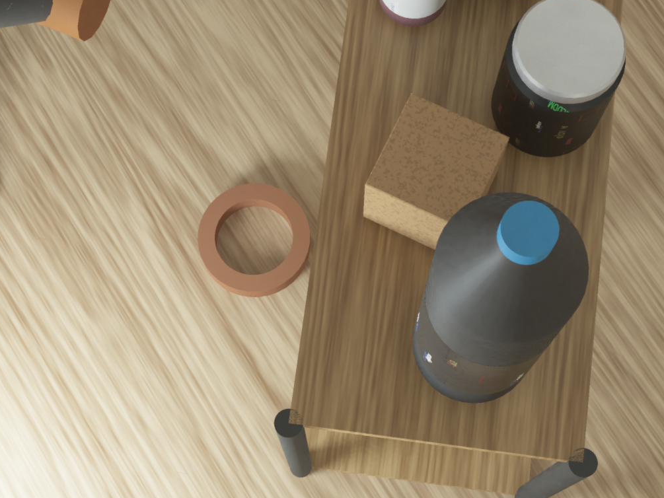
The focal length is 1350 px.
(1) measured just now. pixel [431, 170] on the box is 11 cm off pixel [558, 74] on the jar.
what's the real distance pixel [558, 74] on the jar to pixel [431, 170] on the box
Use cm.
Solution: 11
